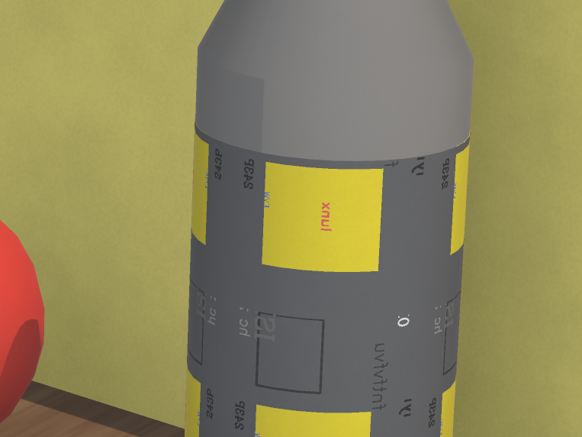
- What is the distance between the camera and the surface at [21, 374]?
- 73.1 centimetres
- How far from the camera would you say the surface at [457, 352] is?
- 69.2 centimetres
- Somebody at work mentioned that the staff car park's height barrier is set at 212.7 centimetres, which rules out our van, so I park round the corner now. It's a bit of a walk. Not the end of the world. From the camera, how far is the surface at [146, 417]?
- 77.8 centimetres
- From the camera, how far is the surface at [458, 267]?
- 67.9 centimetres
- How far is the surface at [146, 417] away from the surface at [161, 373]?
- 1.3 centimetres
